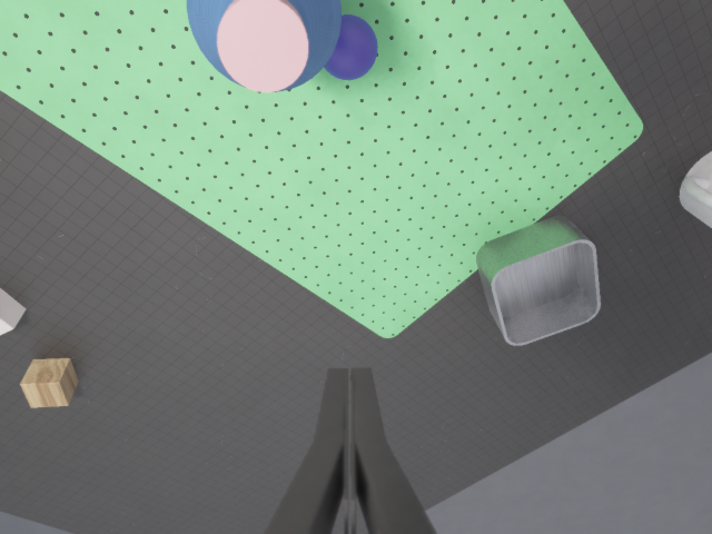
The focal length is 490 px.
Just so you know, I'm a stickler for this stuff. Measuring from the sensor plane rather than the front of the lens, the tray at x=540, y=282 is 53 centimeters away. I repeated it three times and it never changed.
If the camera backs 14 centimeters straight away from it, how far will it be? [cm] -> 67 centimeters
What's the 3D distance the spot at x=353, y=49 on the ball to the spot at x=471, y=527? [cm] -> 231 centimeters
